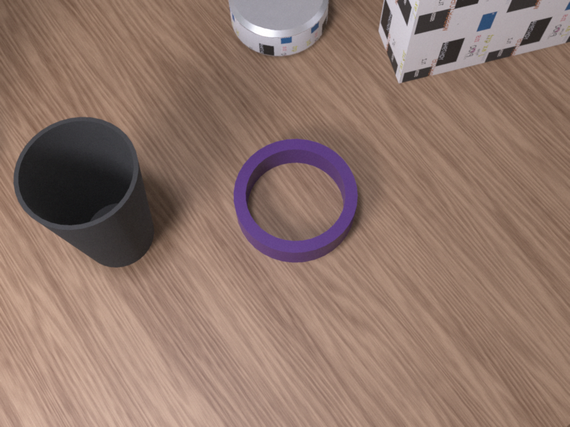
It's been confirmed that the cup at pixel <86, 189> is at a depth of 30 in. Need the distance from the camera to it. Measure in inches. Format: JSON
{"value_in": 30}
